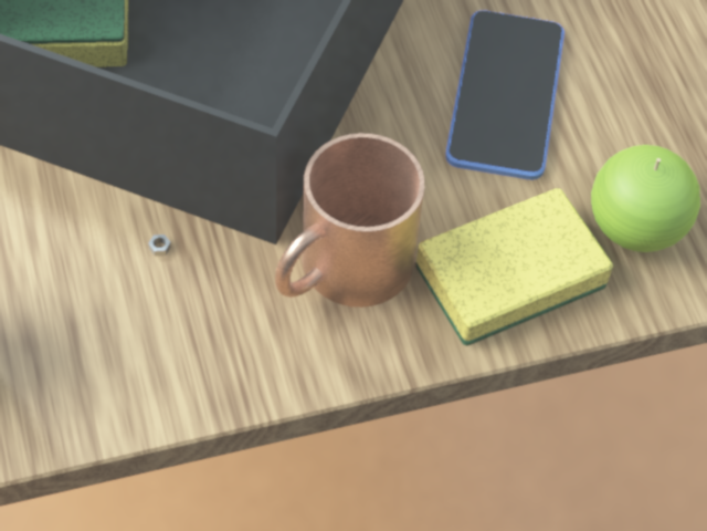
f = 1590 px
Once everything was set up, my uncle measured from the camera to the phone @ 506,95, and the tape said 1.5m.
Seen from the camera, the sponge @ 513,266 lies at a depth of 1.37m.
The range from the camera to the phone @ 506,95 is 1.5m.
